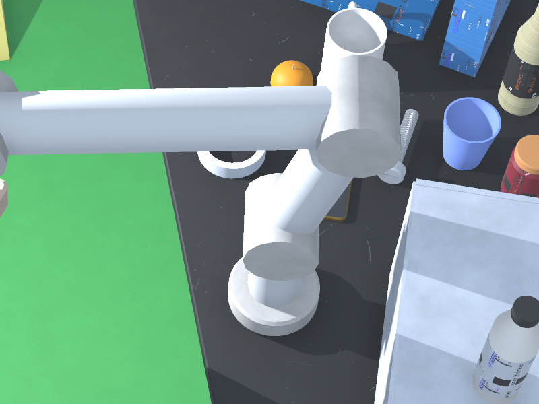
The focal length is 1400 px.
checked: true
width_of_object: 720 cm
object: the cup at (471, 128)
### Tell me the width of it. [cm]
720 cm can't be right. It looks like about 8 cm.

